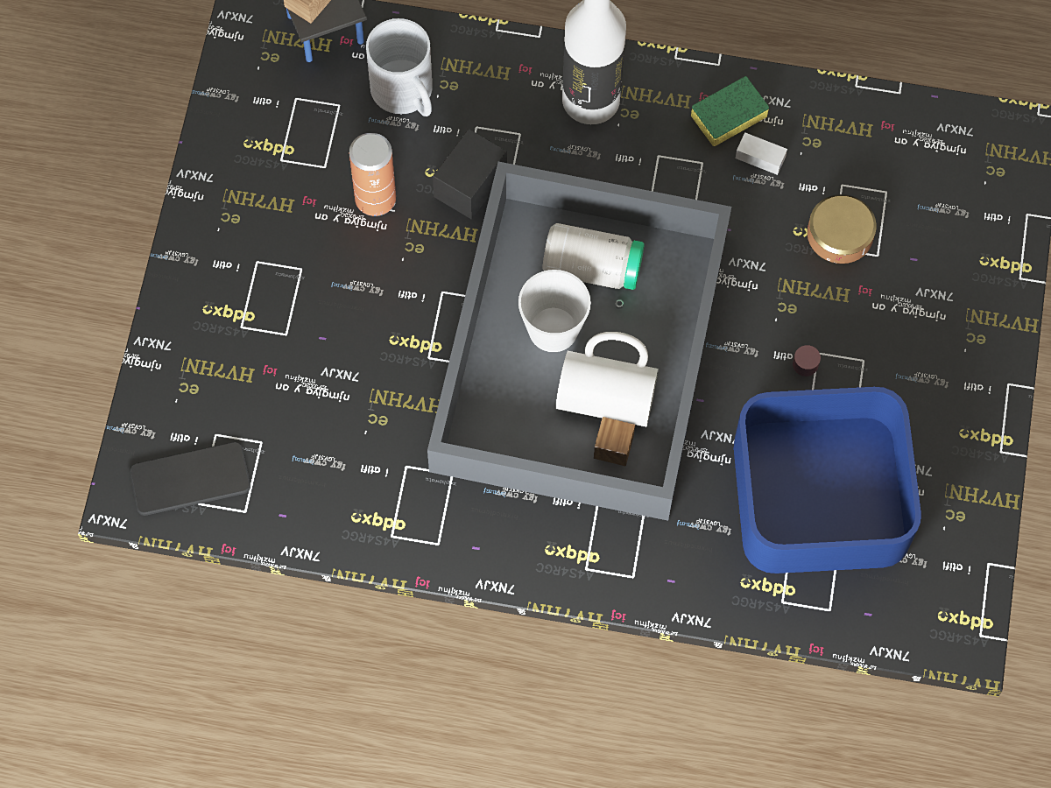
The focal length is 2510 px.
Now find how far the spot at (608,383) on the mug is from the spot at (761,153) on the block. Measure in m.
0.4 m
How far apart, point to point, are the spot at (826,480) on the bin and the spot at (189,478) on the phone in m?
0.78 m
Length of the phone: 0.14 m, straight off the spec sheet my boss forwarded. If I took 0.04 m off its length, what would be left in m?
0.1 m
